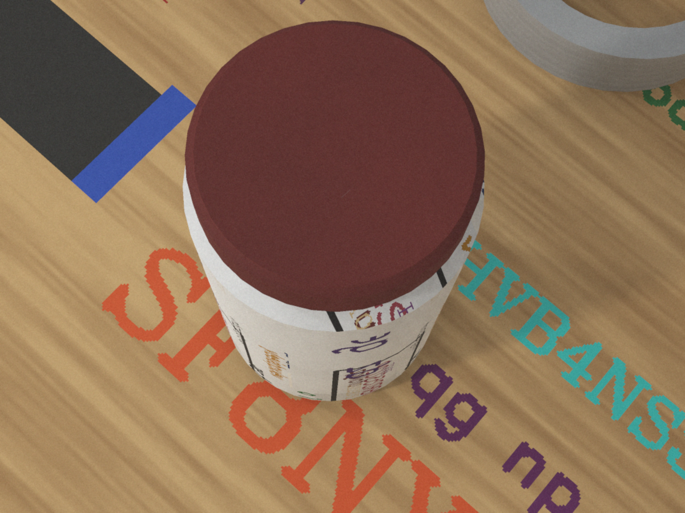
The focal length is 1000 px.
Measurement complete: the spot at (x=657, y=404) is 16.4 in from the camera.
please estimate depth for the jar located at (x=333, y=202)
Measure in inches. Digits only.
10.5
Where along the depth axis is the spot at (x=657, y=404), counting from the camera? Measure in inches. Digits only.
16.4
